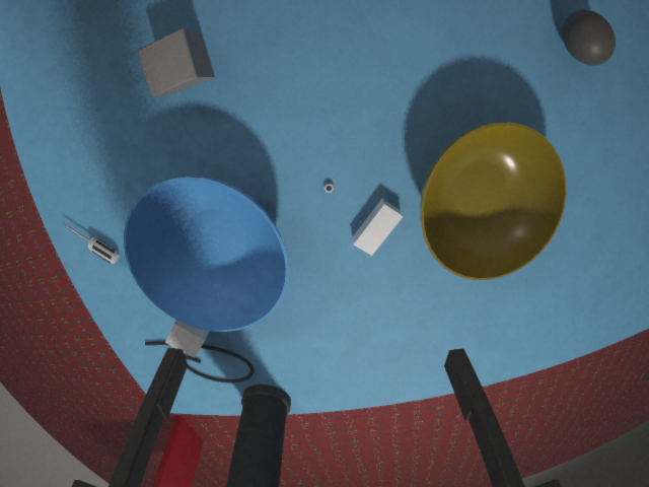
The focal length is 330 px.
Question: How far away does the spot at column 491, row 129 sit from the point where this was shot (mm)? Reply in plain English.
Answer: 294mm or so.

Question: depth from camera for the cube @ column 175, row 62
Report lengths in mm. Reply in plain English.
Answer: Around 253mm.

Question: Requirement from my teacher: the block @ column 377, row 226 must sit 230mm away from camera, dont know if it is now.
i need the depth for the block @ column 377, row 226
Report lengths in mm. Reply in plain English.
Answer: Maybe 367mm.

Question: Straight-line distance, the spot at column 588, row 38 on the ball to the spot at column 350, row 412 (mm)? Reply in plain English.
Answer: My estimate is 2283mm.

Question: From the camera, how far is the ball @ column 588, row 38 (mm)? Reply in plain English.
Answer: Estimated at 216mm.

